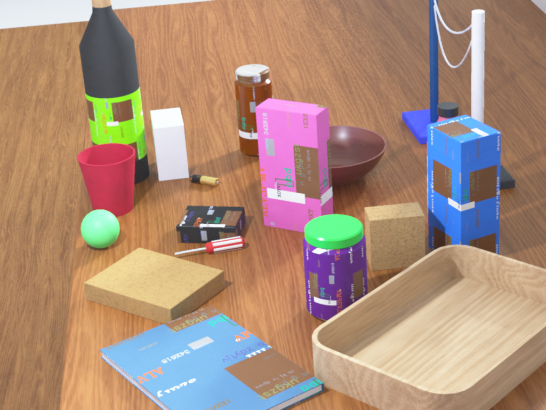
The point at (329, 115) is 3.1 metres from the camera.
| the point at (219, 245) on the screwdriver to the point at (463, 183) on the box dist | 0.5 metres |
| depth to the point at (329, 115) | 3.1 metres |
